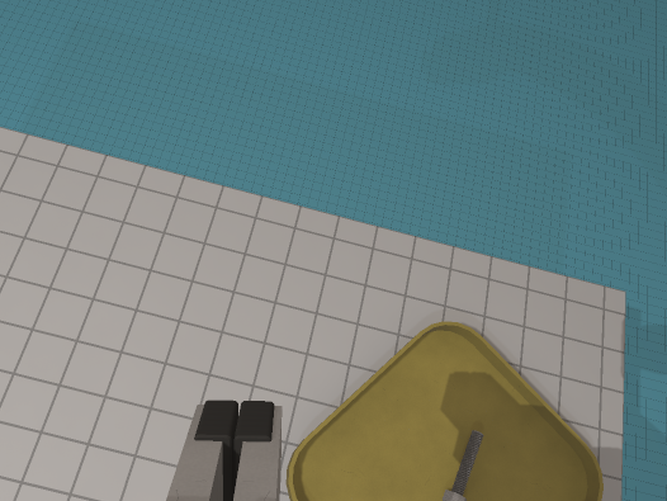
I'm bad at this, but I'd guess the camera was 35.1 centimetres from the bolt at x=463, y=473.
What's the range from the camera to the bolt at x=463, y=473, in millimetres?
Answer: 463 mm
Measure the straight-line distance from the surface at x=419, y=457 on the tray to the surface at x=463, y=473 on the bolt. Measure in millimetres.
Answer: 35 mm
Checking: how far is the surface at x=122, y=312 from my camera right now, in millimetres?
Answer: 482 mm
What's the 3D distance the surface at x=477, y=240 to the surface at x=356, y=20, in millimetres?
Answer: 664 mm
